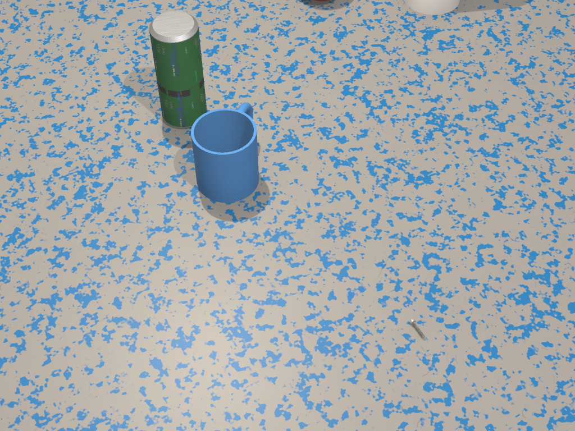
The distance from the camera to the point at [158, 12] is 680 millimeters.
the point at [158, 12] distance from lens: 680 millimeters
